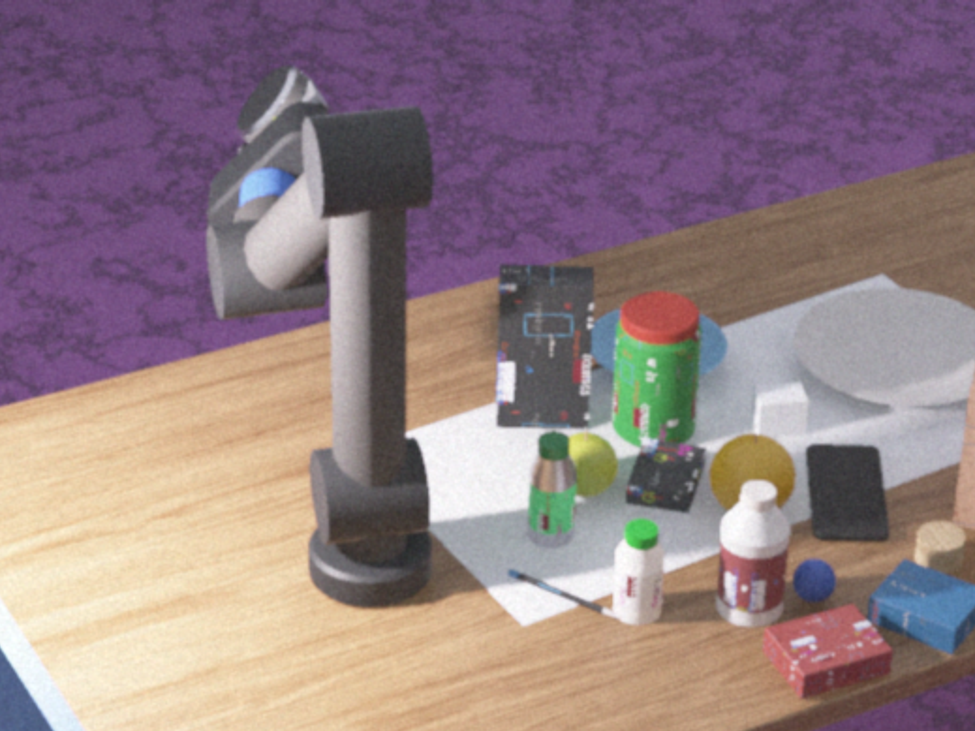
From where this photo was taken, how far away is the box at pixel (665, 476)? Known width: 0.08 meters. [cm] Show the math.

Actual span ≈ 8.0 cm (from the question)
Edges: (632, 470), (697, 481)
Apparent span = √((697 − 632)² + (481 − 470)²) = 66 px
Focal length ≈ 3110 px
Depth = focal length × actual span ÷ apparent span = 3110 × 8.0 ÷ 66 = 377.0 cm
